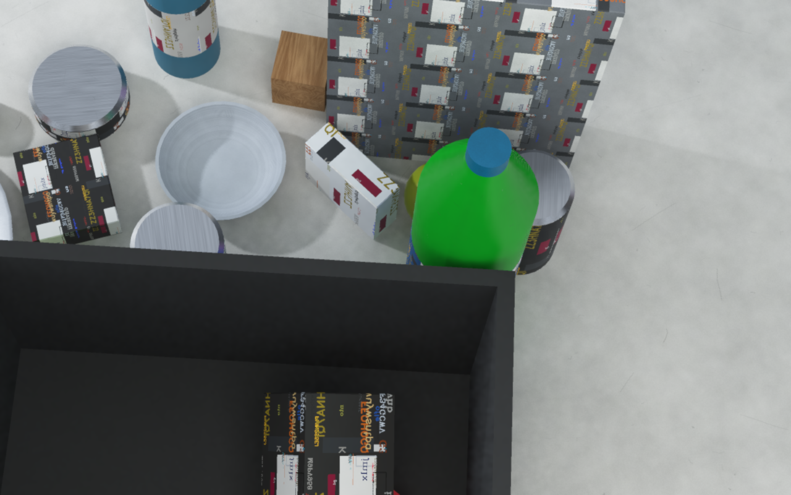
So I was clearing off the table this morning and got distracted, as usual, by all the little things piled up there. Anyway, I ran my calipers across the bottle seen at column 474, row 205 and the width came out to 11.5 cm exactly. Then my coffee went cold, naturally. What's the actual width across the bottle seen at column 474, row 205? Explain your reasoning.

Real span ≈ 11.5 cm (from the question)
Answer: 11.5 cm
